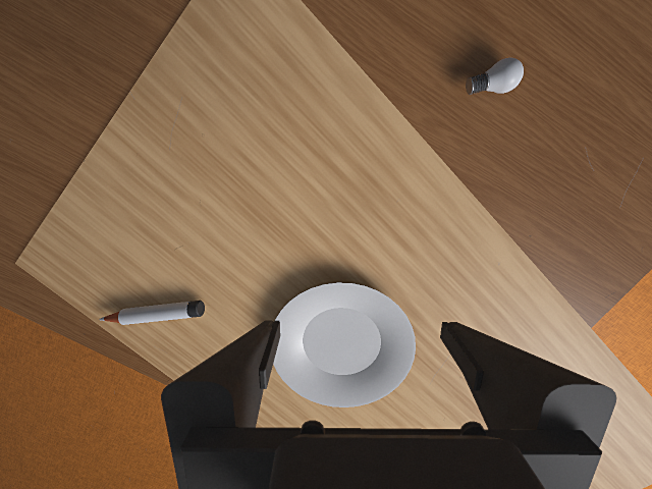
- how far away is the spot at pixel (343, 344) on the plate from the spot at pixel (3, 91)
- Close to 14.6 inches.
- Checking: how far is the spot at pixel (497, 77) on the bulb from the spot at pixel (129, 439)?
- They're about 67.5 inches apart.
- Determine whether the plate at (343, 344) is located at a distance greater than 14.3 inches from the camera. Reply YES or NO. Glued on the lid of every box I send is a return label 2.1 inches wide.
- NO.
